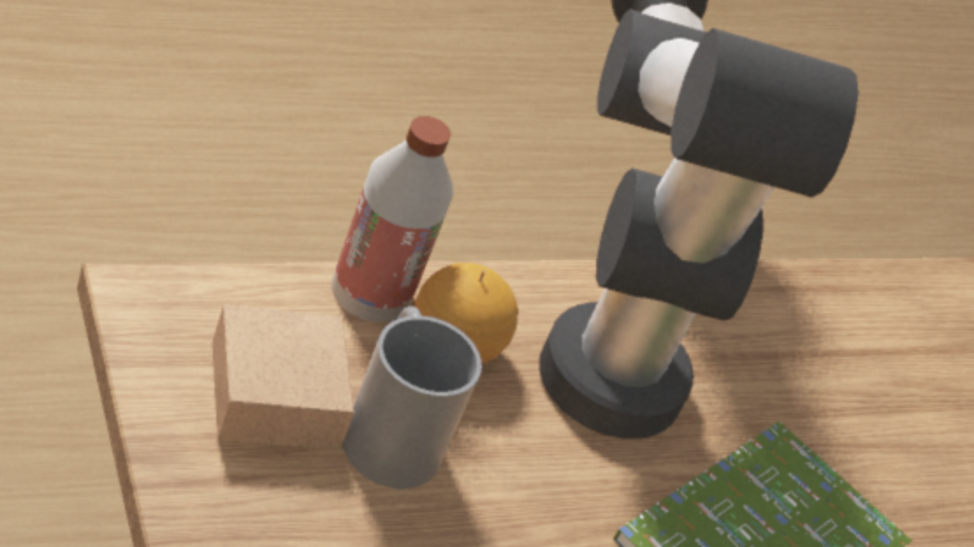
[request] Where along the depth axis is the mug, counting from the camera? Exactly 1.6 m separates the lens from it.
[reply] 1.6 m
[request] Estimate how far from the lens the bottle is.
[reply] 1.7 m
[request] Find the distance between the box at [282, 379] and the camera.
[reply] 1.6 m
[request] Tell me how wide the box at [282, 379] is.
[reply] 0.1 m
